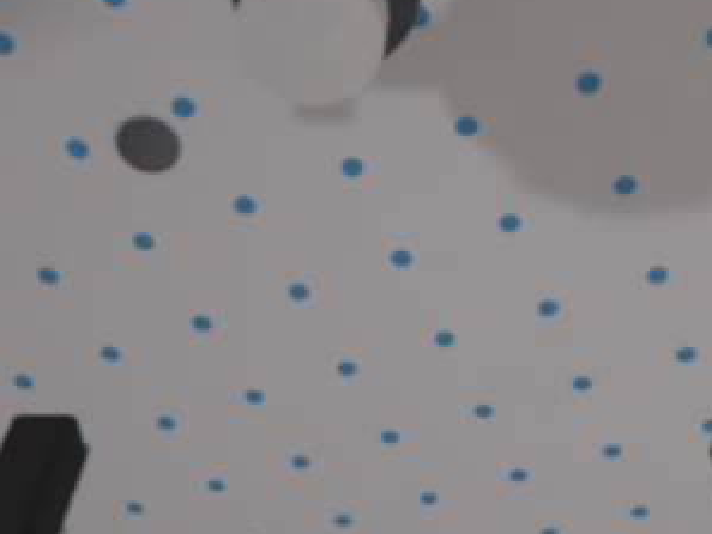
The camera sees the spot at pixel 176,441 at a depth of 39 cm.
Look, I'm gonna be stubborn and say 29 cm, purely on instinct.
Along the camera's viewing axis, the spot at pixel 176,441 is 39 cm out.
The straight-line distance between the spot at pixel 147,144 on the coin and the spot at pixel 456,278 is 12 cm.
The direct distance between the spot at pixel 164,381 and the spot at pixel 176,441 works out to 3 cm.
